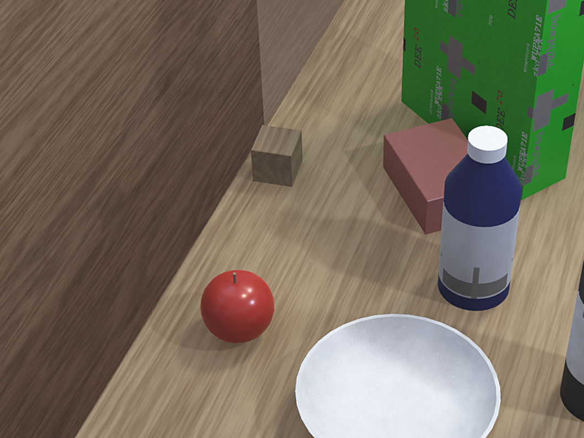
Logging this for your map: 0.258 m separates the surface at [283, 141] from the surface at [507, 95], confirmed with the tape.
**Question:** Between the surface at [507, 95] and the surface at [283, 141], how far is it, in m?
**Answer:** 0.258 m.

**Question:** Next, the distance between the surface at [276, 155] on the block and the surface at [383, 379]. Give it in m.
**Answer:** 0.318 m.

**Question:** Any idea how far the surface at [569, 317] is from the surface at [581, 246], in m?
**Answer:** 0.108 m.

